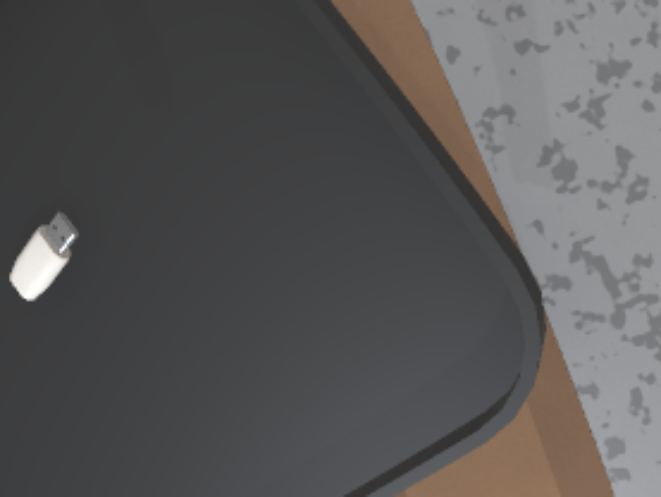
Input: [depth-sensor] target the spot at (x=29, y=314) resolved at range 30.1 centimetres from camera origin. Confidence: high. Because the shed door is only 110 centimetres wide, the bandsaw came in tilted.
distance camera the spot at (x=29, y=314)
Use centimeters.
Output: 30.1 centimetres
